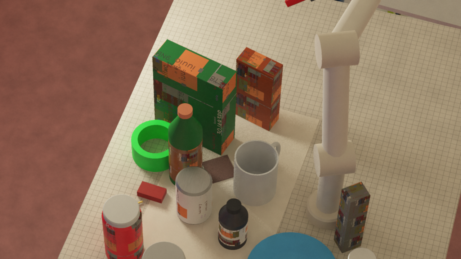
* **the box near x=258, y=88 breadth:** 0.1 m
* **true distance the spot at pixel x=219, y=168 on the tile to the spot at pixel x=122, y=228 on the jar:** 0.33 m
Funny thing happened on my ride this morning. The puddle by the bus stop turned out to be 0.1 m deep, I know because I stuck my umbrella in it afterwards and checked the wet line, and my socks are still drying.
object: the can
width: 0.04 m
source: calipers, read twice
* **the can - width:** 0.04 m
